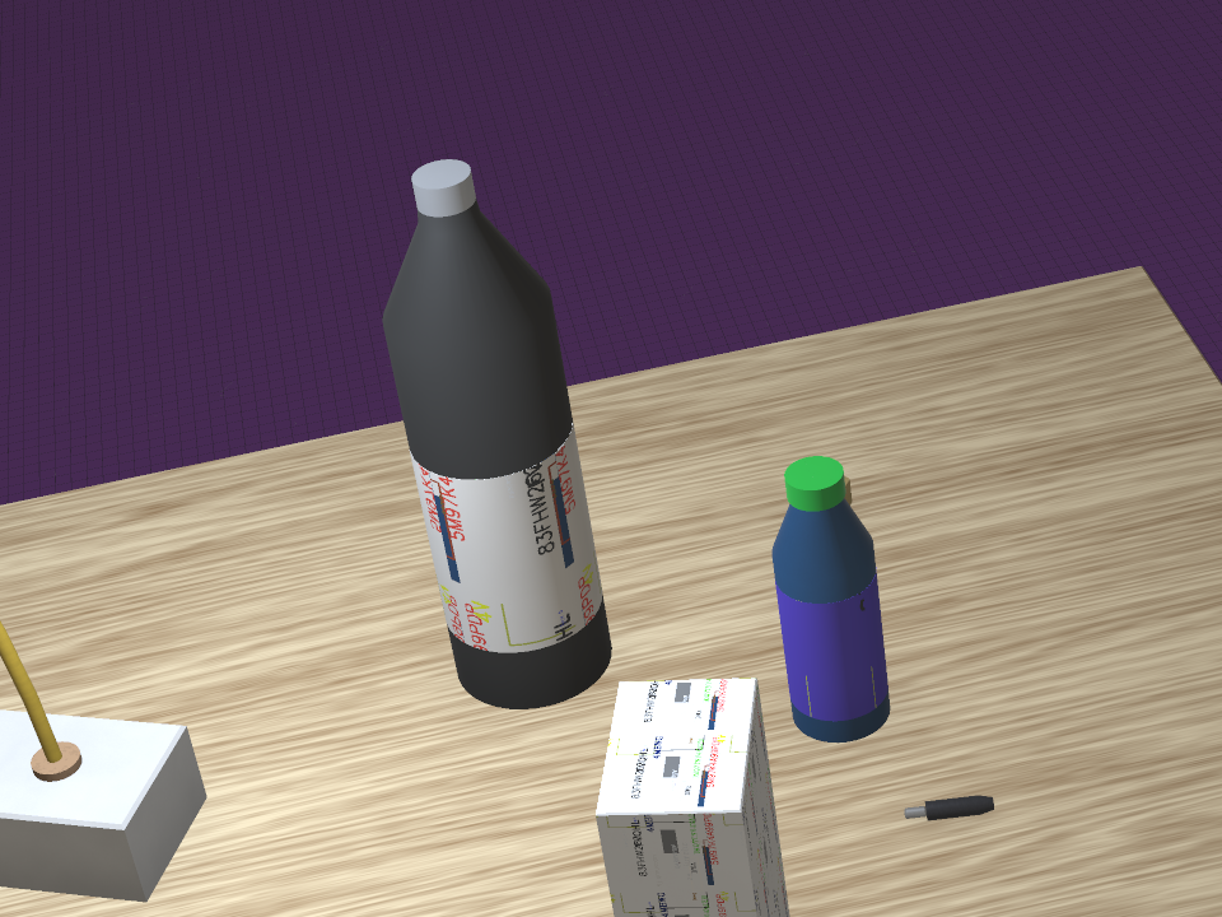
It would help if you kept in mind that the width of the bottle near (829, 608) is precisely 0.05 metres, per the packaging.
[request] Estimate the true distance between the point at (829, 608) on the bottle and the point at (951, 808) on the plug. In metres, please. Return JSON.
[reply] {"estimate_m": 0.11}
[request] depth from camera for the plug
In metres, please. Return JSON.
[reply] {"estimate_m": 1.38}
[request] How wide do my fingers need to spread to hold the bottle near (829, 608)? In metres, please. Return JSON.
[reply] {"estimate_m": 0.05}
